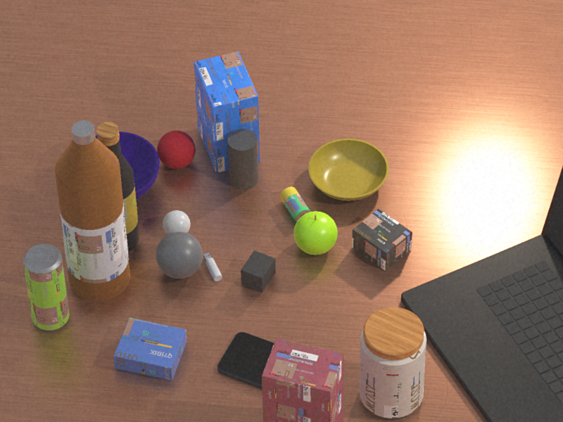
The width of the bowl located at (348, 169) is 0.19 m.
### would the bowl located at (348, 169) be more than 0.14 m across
Yes.

